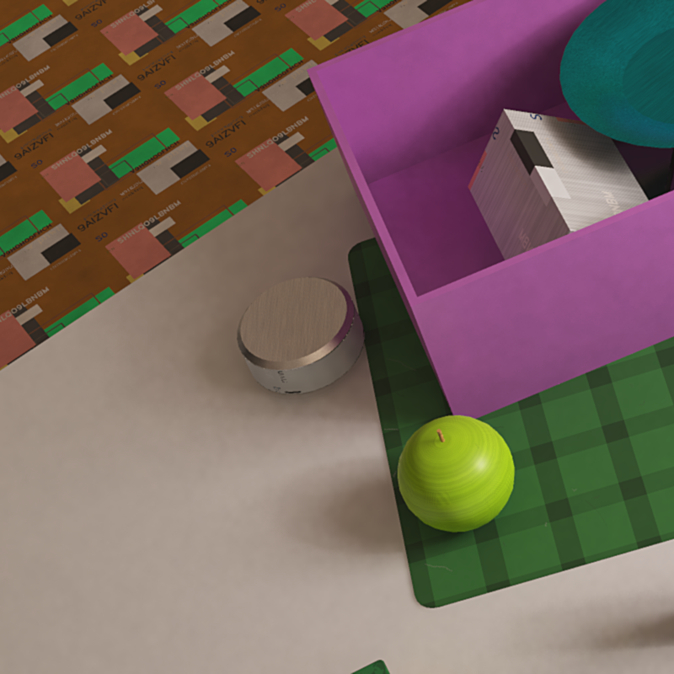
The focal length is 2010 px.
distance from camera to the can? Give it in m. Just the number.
1.37
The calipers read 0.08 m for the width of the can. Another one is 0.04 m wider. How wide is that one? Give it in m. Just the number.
0.12
